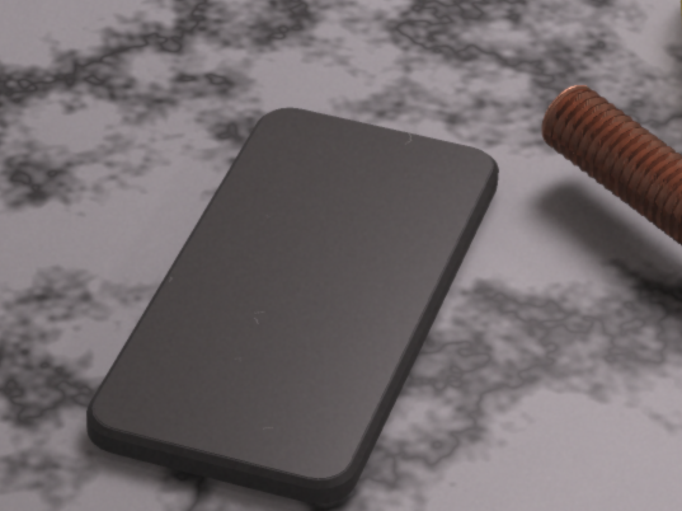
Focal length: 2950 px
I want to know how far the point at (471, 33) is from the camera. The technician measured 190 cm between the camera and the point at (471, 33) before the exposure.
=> 190 cm
